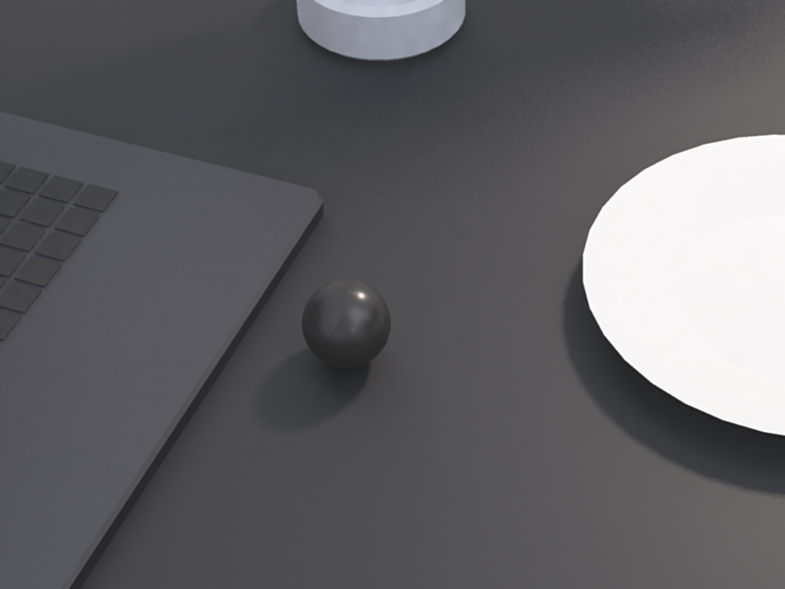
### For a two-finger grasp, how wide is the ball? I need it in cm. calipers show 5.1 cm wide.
The ball has a width of 5.1 cm.

